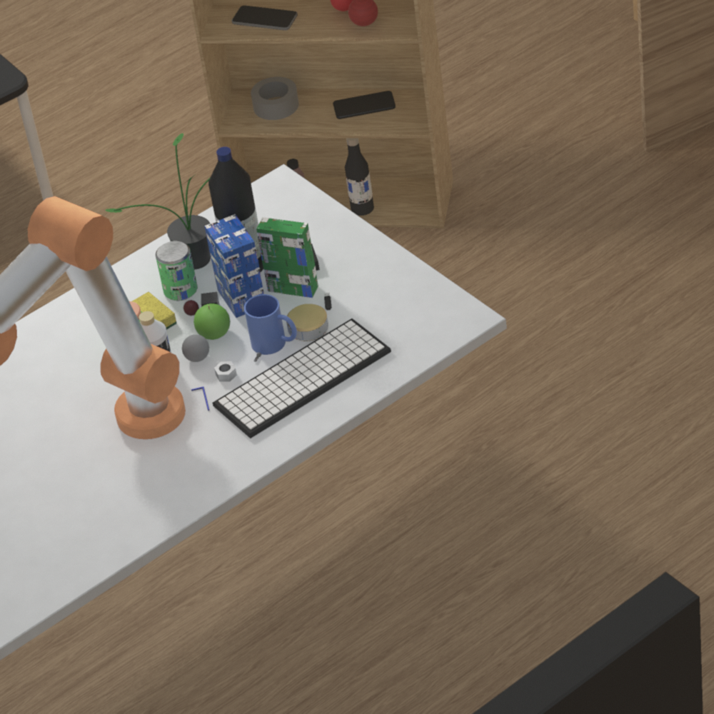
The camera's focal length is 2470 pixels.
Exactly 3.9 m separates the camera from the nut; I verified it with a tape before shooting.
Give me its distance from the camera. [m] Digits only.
3.9
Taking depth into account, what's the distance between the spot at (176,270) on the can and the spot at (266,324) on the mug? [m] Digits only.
0.2
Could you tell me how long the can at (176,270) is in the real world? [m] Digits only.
0.1
